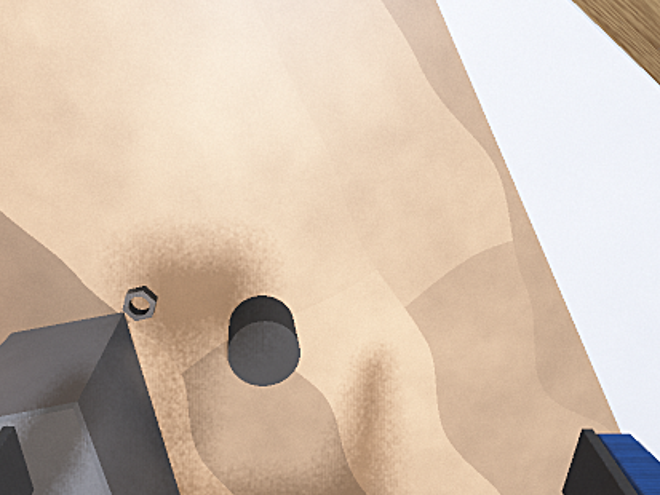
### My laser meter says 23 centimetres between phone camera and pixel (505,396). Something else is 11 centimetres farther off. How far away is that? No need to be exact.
34 centimetres

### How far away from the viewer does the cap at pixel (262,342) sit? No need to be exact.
18 centimetres

